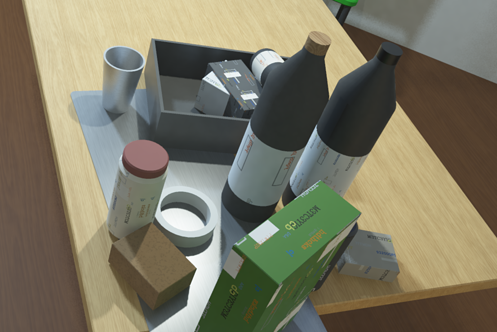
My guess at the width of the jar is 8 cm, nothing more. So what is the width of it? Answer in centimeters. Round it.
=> 6 cm
